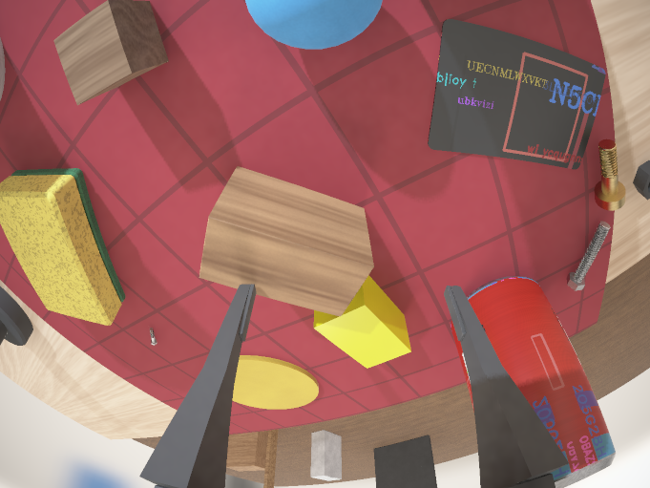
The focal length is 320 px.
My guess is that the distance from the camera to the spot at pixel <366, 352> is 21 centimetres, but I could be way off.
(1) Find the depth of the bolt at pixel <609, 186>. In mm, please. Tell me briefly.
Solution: 111 millimeters or so.
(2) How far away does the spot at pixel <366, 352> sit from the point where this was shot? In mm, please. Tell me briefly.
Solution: Somewhere near 165 millimeters.
